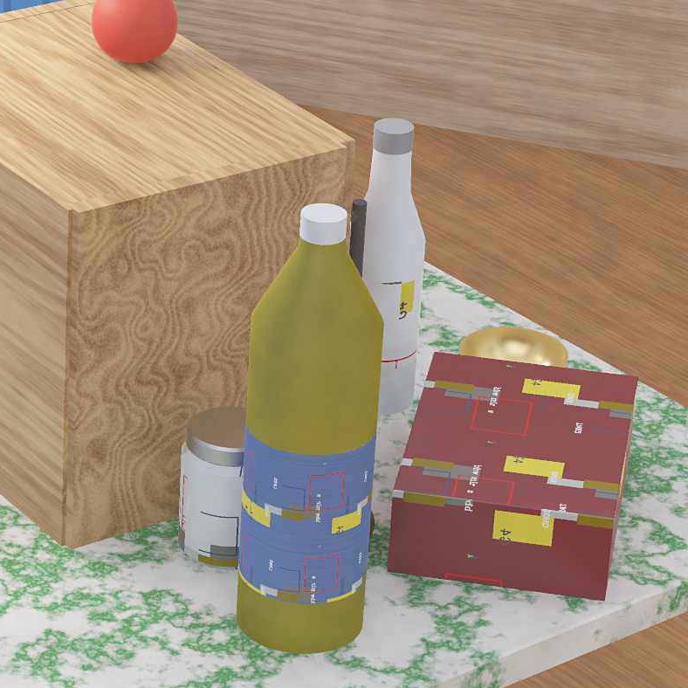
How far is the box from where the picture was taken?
about 232cm

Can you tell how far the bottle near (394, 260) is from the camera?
about 247cm

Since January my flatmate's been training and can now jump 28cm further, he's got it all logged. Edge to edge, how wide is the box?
about 16cm

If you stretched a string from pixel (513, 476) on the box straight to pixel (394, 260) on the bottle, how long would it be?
about 23cm

